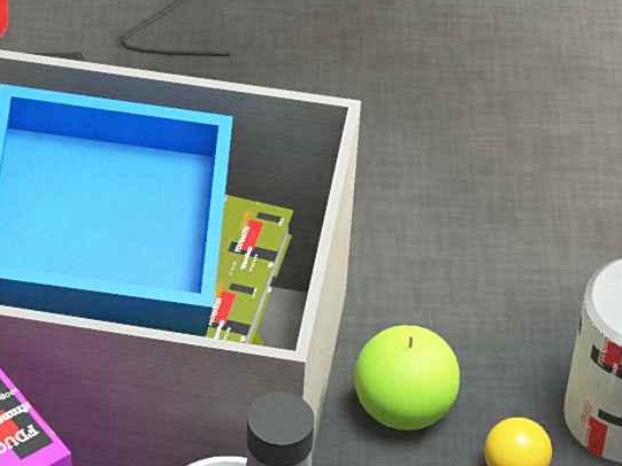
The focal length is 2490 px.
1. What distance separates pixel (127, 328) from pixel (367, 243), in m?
0.31
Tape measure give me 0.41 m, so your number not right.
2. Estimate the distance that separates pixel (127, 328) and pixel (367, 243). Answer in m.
0.41
